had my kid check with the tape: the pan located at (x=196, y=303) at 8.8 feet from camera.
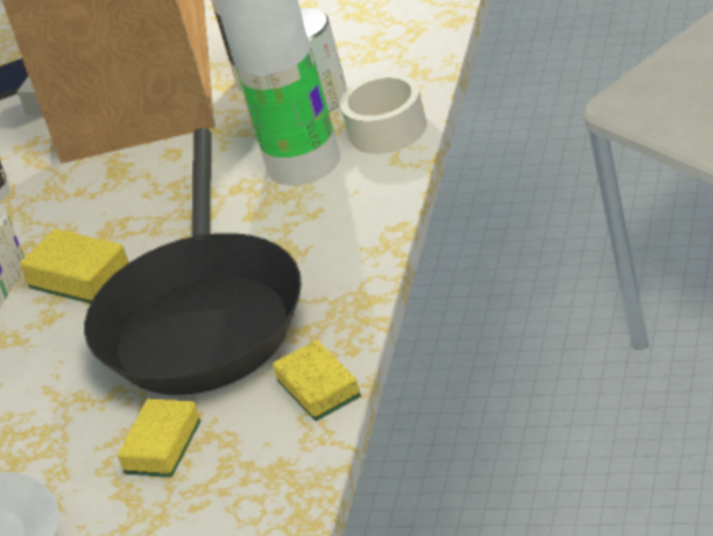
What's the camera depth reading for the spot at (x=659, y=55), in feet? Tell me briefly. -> That's 12.2 feet.
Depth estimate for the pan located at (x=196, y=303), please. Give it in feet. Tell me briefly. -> You said it's 8.8 feet.
